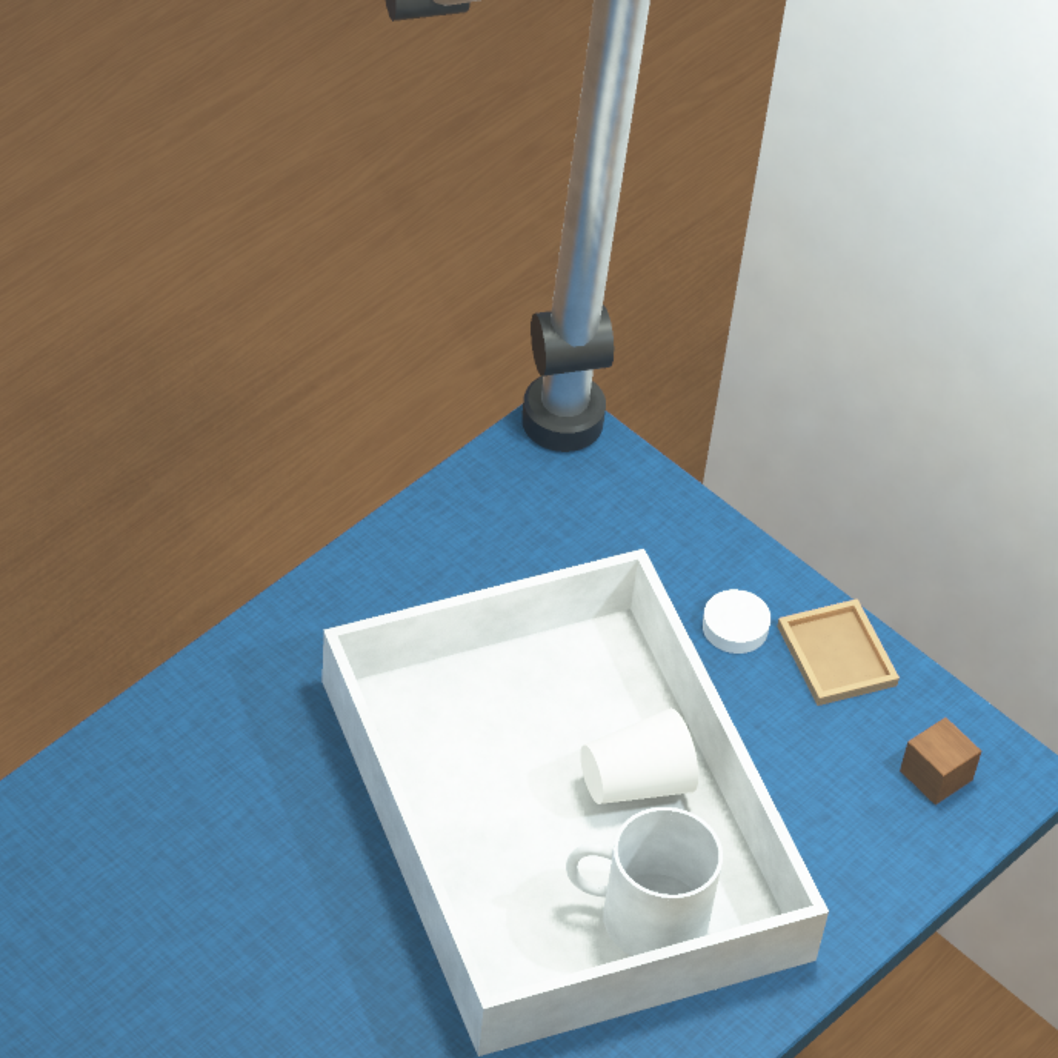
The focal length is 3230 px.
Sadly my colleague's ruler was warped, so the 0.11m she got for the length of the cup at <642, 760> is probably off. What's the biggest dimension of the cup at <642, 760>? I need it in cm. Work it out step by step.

Distance from the camera ≈ 274.7 cm
Edge pixels: (587, 781), (692, 746)
Size in the image = √((692 − 587)² + (781 − 746)²) = 111 px
Physical size = distance from the camera × size in the image / focal length = 274.7 × 111 / 3230 = 9.4 cm
